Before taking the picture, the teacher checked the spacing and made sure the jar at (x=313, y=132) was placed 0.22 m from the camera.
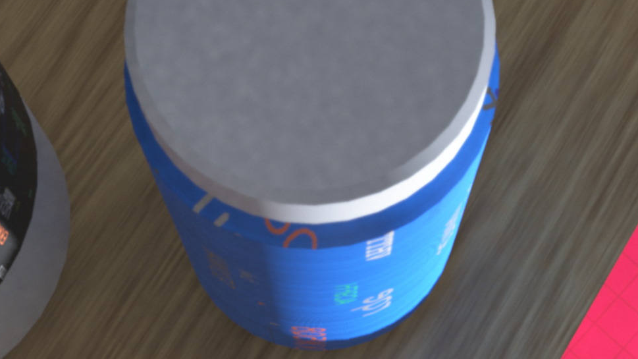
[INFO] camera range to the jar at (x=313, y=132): 0.22 m
